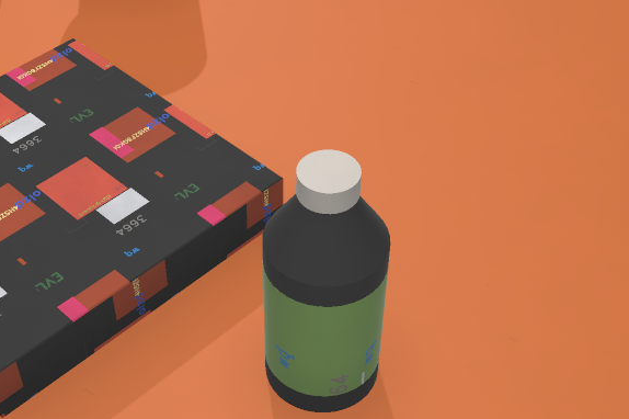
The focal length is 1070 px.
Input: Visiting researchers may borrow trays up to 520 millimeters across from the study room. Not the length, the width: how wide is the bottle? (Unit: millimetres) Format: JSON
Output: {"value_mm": 60}
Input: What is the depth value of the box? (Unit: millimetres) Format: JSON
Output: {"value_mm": 629}
